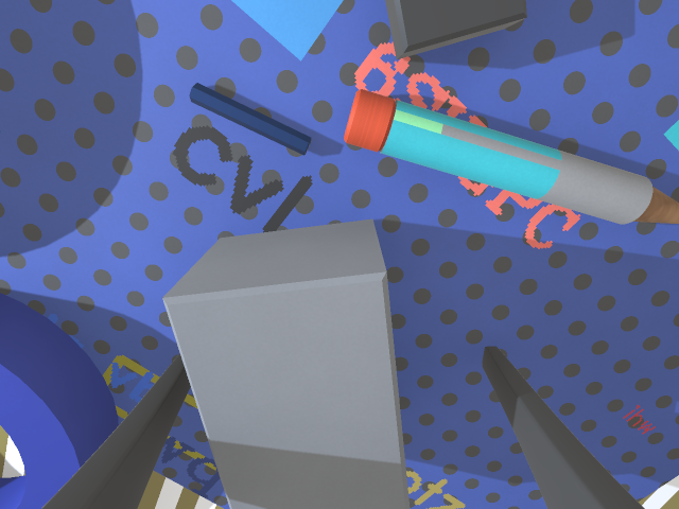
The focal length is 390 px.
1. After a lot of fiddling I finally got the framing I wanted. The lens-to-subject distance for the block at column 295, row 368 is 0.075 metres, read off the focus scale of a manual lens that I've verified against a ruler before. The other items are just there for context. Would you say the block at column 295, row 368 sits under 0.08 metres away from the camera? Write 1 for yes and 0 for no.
1
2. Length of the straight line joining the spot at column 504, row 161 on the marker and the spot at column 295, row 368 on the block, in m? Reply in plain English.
It comes to 0.062 metres.
